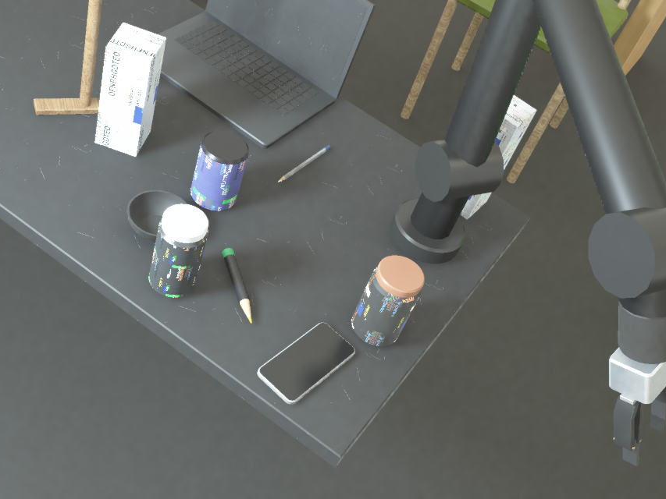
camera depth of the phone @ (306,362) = 1291 millimetres
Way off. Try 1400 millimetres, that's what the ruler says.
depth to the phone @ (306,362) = 1400 millimetres
